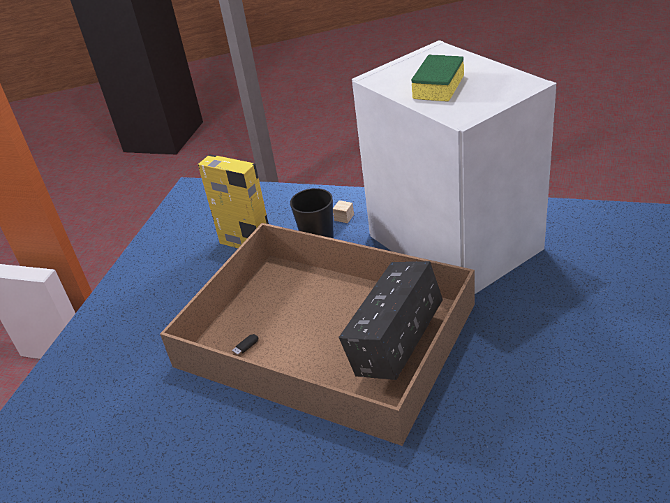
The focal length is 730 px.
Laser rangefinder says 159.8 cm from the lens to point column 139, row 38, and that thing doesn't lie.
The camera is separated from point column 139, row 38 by 159.8 cm.
